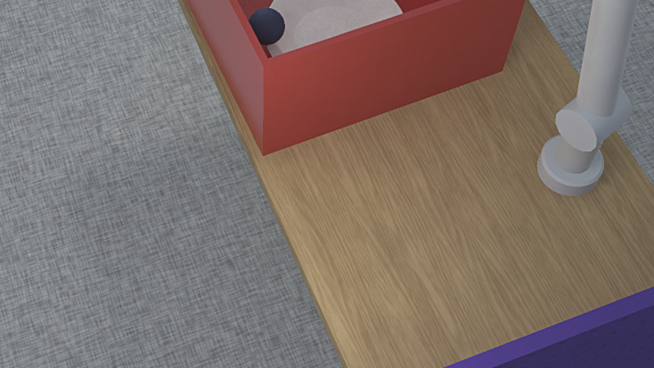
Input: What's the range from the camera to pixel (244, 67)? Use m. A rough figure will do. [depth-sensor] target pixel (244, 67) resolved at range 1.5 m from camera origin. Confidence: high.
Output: The depth is 1.5 m.
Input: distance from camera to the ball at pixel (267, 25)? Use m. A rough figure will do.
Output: 1.6 m from the camera.
